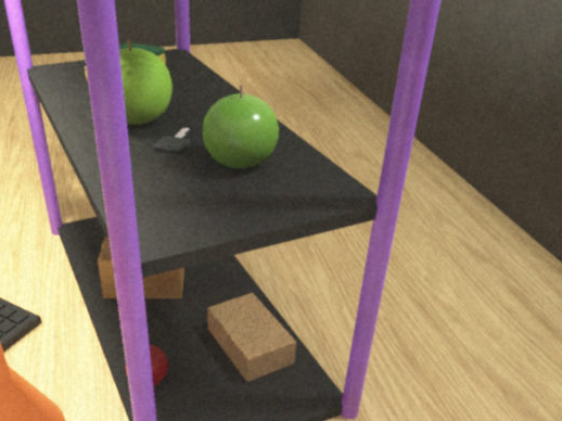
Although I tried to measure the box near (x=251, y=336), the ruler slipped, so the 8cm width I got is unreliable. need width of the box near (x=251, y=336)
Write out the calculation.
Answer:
Depth ≈ 63.5 cm
Opposite edges: (226, 353), (274, 318)
Size in pixels = √((274 − 226)² + (353 − 318)²) = 59 px
Focal length ≈ 590 px
True size = depth × size in pixels / focal length = 63.5 × 59 / 590 = 6.3 cm
